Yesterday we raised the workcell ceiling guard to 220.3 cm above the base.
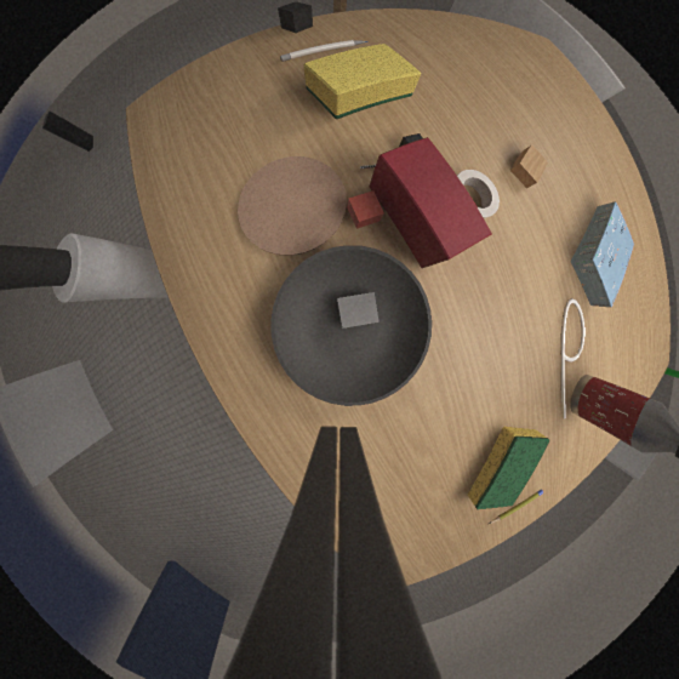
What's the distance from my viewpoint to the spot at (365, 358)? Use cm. 21.5
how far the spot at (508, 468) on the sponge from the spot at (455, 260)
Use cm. 23.1
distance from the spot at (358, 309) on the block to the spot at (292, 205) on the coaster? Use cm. 10.6
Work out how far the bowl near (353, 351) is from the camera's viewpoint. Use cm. 21.4
